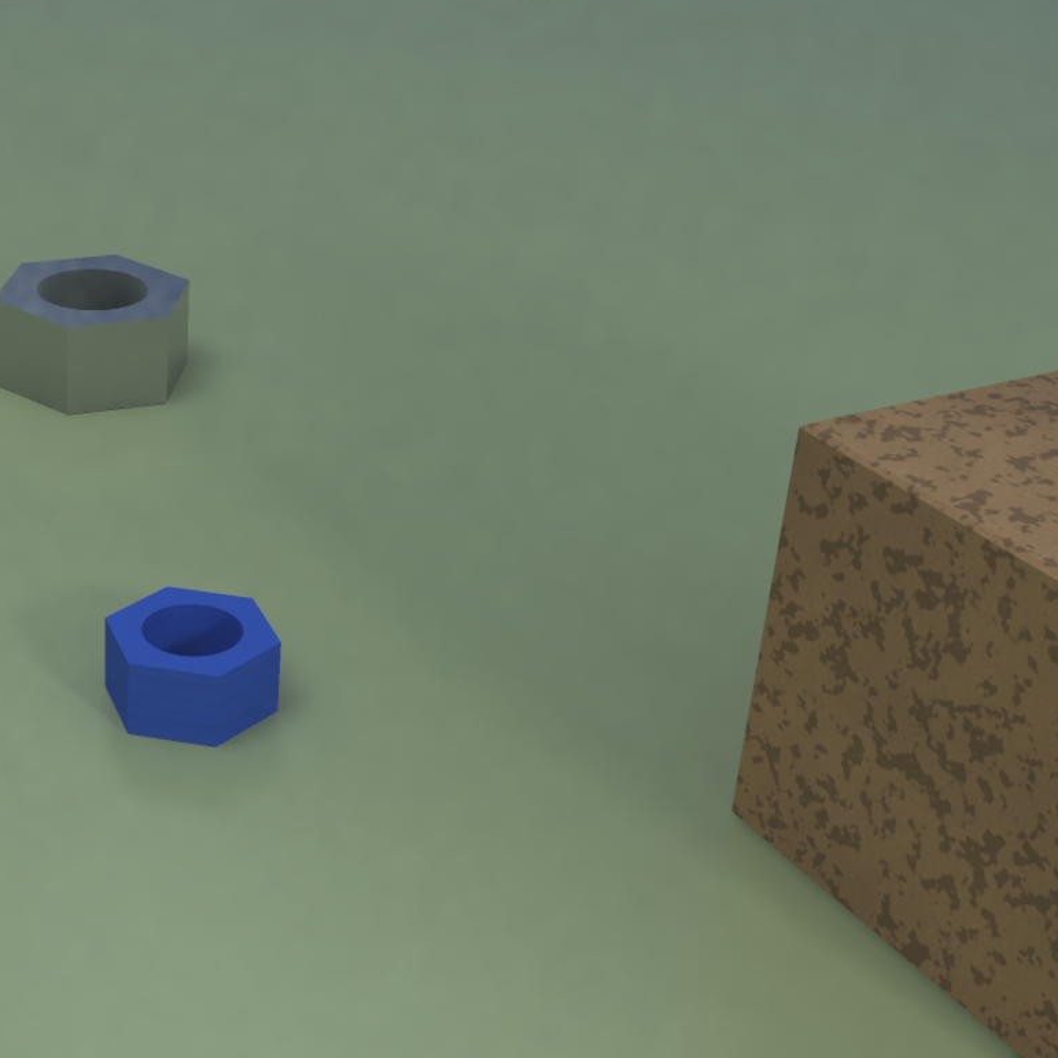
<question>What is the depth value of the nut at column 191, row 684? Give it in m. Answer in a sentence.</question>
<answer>I'd estimate 0.329 meters.</answer>
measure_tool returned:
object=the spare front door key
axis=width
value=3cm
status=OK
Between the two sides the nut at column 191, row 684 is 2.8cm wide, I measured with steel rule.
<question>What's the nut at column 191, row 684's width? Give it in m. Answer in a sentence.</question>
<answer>The answer is 0.028 meters.</answer>
